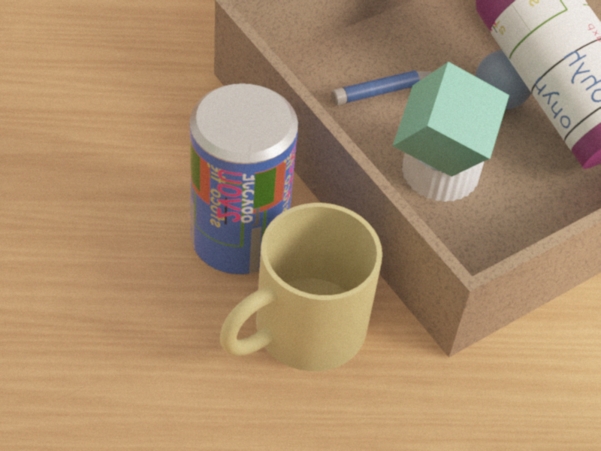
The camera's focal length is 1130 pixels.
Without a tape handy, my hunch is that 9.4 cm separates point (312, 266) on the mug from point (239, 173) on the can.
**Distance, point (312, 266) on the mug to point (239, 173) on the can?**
10.4 cm

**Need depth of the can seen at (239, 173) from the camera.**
67.9 cm

